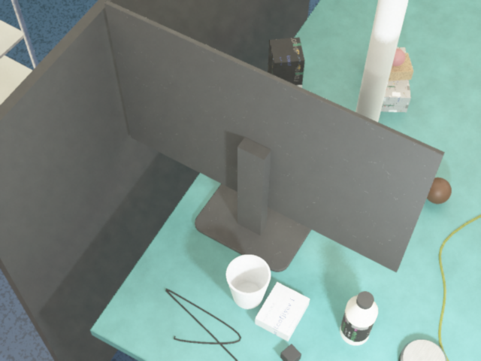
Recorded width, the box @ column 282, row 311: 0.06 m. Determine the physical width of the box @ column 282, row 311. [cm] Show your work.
True size = 6.0 cm (from the question)
Answer: 6.0 cm
